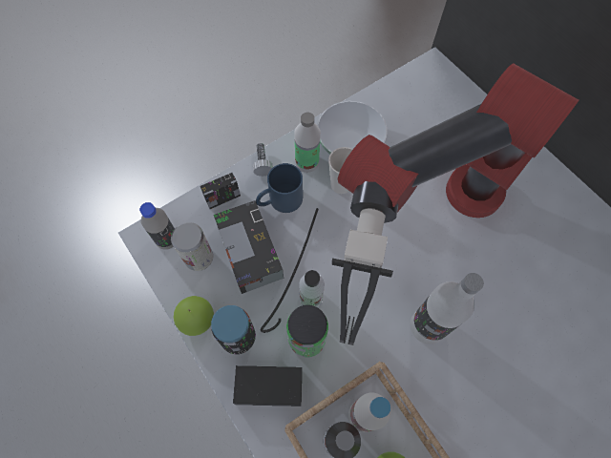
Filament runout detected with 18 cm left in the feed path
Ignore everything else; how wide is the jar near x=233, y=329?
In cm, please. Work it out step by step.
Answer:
Distance from the camera ~ 88.7 cm
Endpoints: (216, 338), (251, 321)
Span in pixels = sqrt((251 - 216)**2 + (338 - 321)**2) = 39 px
Focal length ~ 480 px
Real span = distance from the camera * span in pixels / focal length = 88.7 * 39 / 480 = 7.2 cm
